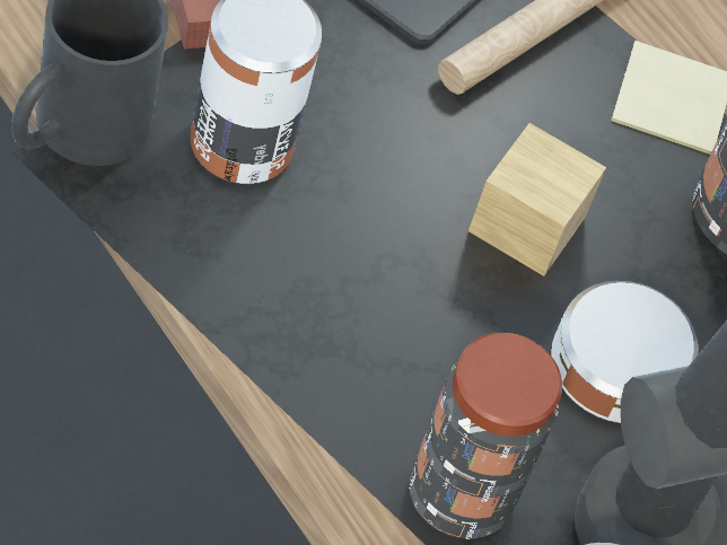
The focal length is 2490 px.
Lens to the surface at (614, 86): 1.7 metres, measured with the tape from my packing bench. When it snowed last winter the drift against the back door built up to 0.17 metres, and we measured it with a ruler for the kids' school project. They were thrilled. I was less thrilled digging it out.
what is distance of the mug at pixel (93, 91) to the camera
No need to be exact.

Roughly 1.5 metres.

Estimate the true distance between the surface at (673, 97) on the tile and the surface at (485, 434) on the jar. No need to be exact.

Roughly 0.4 metres.

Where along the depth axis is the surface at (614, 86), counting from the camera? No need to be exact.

1.7 metres.

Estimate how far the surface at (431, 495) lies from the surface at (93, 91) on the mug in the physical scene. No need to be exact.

Roughly 0.3 metres.

